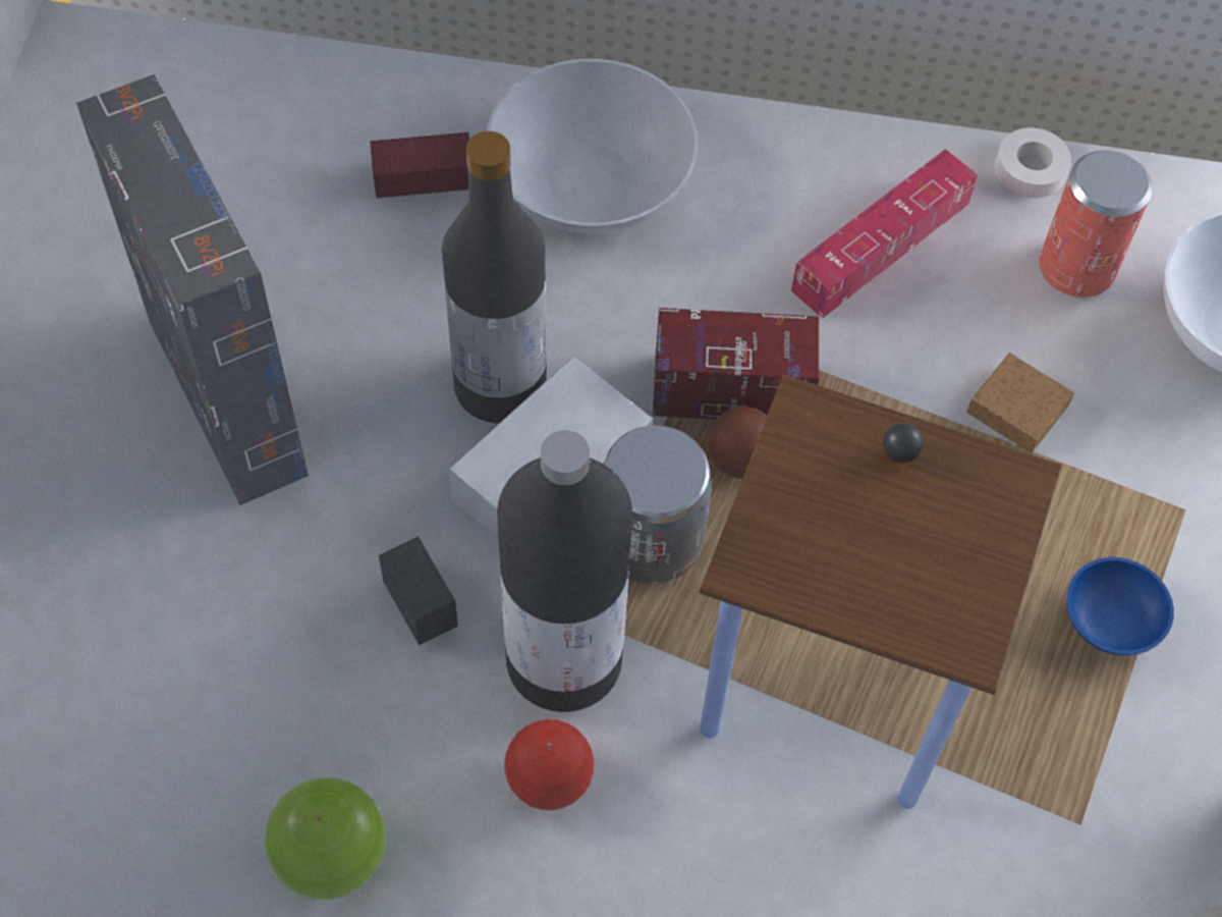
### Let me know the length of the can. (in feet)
0.4

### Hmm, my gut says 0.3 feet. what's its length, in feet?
0.4

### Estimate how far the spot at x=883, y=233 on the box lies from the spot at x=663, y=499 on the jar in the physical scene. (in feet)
1.2

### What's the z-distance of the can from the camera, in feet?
5

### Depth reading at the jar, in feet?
4.5

